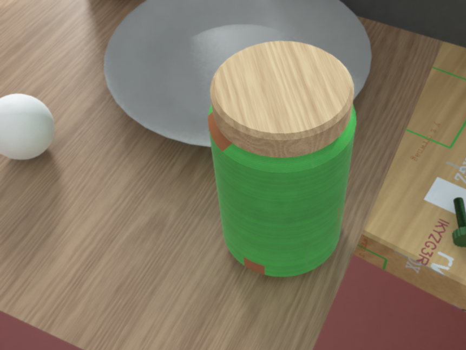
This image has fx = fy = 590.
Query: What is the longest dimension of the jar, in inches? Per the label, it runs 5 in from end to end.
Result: 5 in end to end.
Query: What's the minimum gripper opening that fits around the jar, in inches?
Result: 2.6 in wide.
